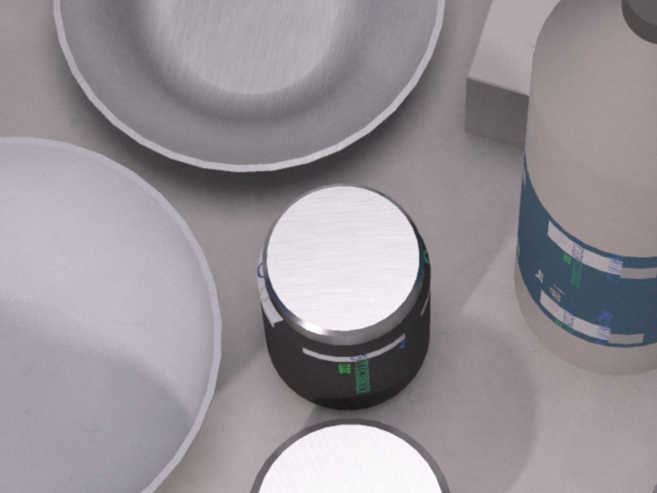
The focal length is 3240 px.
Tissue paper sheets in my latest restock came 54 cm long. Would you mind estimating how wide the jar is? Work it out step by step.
Depth: about 130.3 cm
Edges: (260, 296), (430, 296)
Size in the image = 430 - 260 = 170 px
Actual size = depth * size in the image / focal length = 130.3 * 170 / 3240 = 6.8 cm
